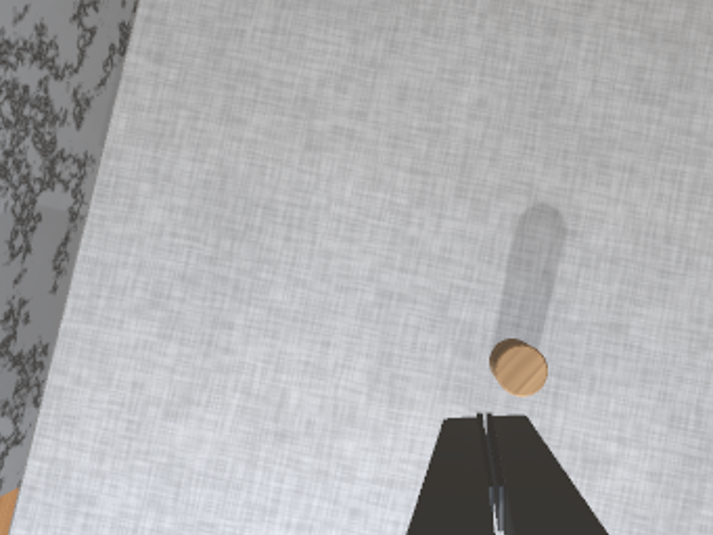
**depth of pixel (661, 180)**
Around 35.1 cm

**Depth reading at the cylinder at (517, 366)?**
Around 31.6 cm

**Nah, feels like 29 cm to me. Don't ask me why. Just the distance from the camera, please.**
Around 31.6 cm

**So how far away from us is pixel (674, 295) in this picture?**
Around 34.8 cm

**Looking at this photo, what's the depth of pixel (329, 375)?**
Around 36.6 cm

